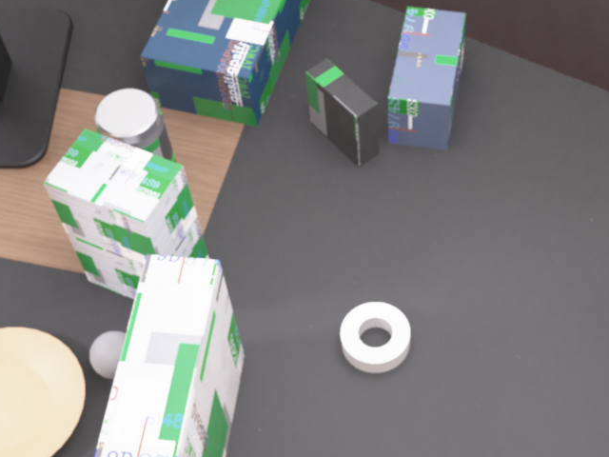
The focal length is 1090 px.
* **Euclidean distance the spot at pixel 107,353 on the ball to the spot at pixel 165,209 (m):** 0.14
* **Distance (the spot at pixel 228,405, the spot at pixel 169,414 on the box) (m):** 0.16
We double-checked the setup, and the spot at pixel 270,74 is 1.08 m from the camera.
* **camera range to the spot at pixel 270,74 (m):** 1.08
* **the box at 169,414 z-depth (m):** 0.74
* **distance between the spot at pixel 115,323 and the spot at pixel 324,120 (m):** 0.27
